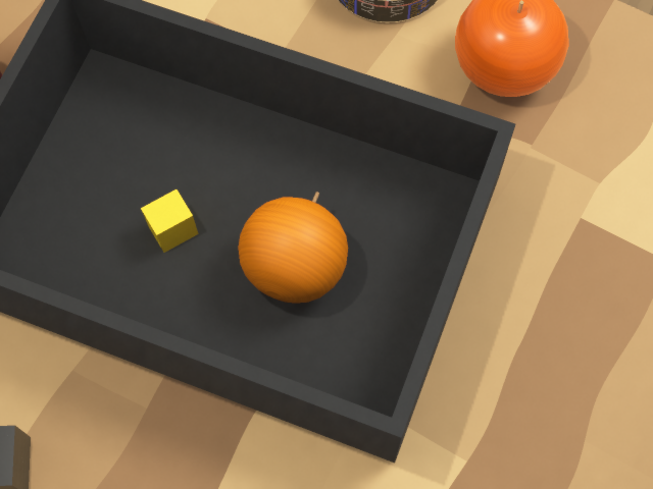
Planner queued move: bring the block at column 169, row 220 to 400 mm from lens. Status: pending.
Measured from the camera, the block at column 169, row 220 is 671 mm away.
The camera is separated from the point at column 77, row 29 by 720 mm.
